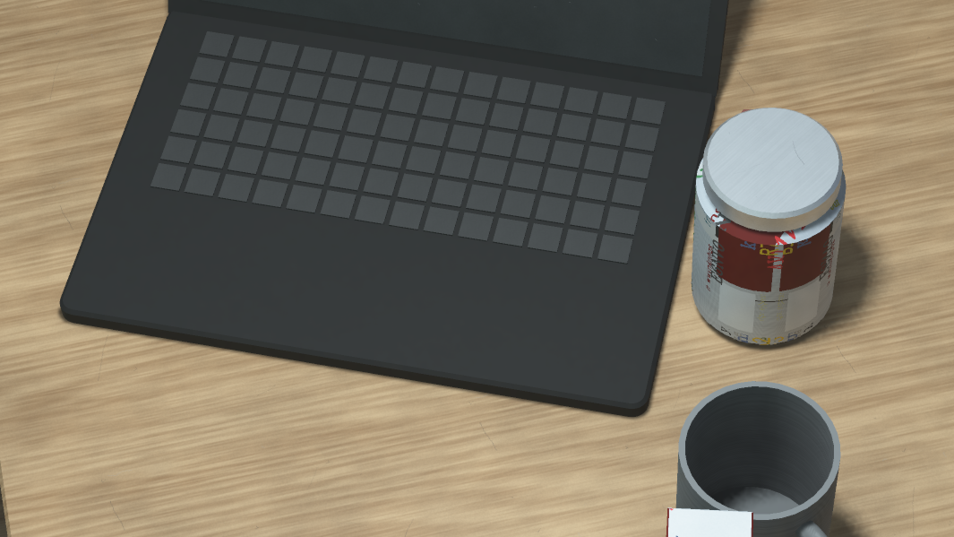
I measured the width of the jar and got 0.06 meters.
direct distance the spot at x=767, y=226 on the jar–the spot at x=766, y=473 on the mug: 0.1 meters
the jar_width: 0.06 meters
